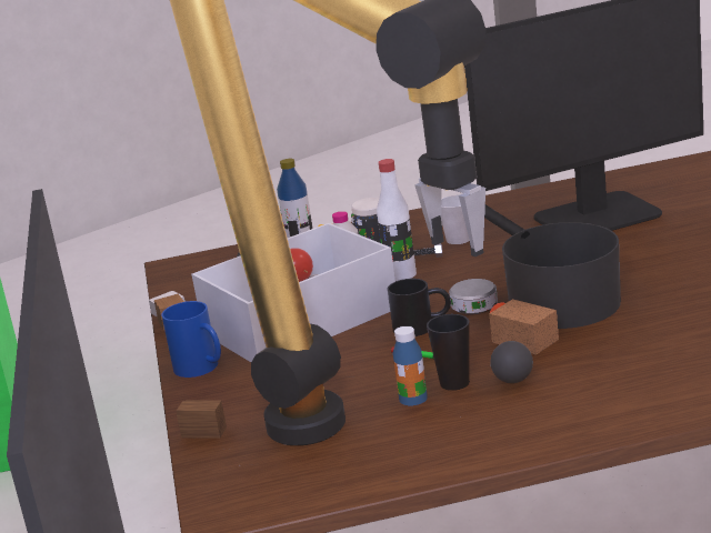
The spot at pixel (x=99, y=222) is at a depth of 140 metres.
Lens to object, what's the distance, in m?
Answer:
It looks closer to 5.66 metres, so I'd double-check that 140 metres.
